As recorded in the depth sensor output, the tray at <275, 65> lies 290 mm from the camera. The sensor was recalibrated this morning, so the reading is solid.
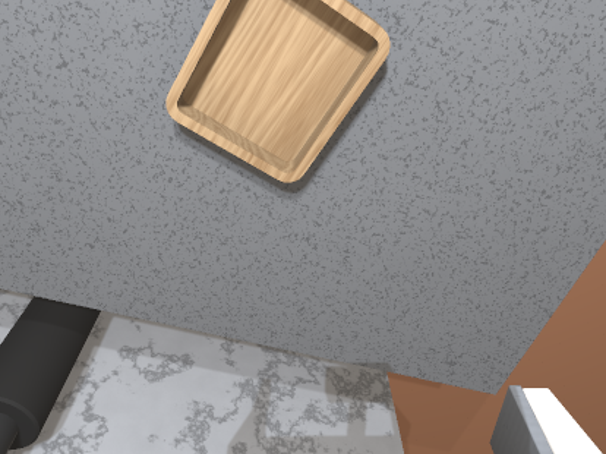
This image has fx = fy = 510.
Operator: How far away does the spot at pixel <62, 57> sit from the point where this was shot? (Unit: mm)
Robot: about 287 mm
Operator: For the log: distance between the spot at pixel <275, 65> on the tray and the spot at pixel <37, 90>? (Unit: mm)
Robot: about 142 mm
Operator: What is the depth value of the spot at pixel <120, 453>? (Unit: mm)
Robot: about 485 mm
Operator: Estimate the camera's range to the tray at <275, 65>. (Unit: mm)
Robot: 290 mm
